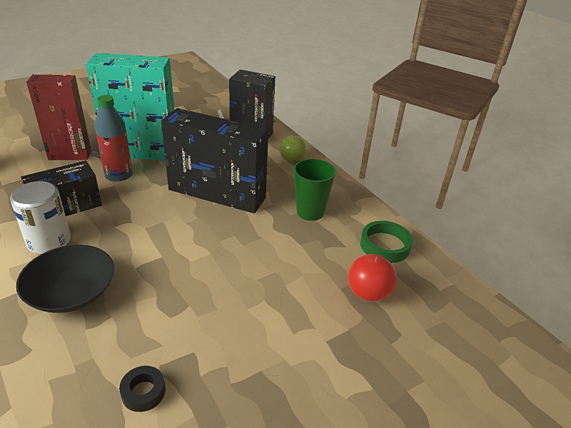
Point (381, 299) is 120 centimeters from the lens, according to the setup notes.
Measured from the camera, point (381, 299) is 120 centimeters away.
